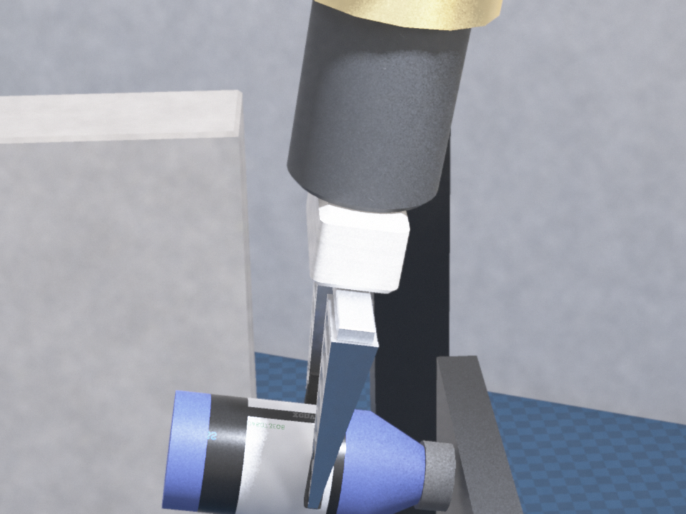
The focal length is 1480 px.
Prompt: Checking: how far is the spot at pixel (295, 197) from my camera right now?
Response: Approx. 276.9 cm.

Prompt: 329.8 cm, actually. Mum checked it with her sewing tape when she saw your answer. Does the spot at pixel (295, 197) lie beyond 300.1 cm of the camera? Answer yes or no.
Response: Yes.

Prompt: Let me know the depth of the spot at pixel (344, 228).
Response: Approx. 66.3 cm.

